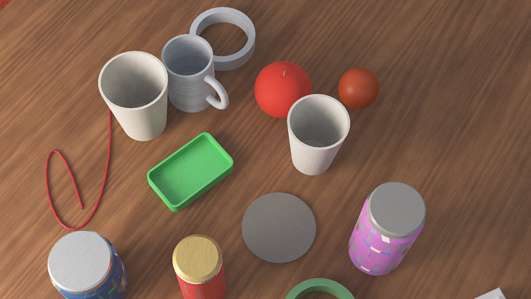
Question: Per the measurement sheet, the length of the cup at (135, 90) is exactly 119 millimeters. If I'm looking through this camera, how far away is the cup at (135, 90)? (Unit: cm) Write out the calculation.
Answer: Actual size = 11.9 cm (from the question)
Edges: (116, 55), (164, 128)
Size in the image = sqrt((164 - 116)**2 + (128 - 55)**2) = 87 px
Focal length ~ 700 px
Distance = focal length * actual size / size in the image = 700 * 11.9 / 87 = 95.7 cm
